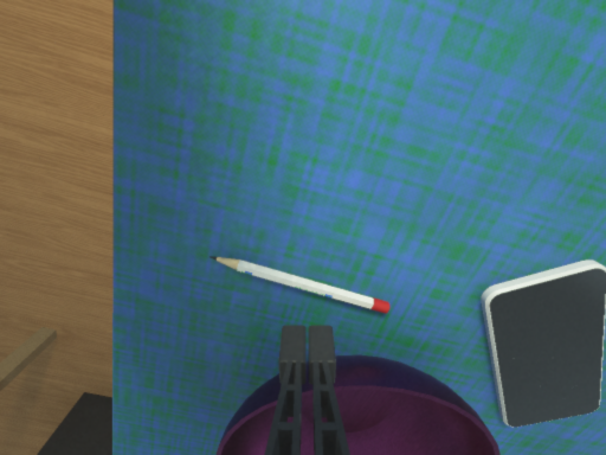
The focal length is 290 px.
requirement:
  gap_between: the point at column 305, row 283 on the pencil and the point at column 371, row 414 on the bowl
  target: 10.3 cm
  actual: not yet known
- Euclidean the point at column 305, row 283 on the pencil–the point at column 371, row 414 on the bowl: 14.7 cm
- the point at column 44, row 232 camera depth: 99 cm
